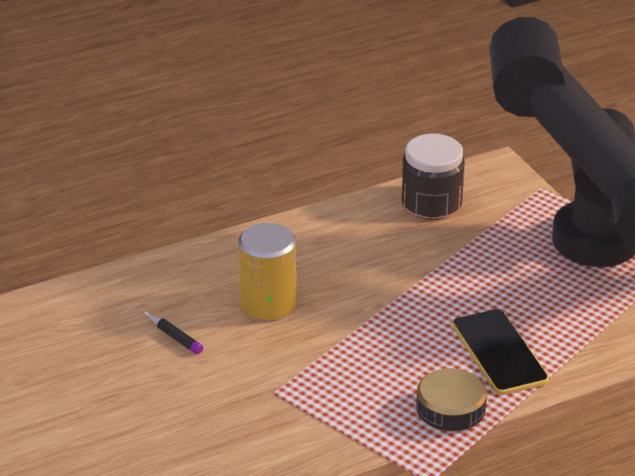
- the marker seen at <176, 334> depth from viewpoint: 2.33 meters
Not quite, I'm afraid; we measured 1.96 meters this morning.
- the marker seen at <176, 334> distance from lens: 1.96 meters
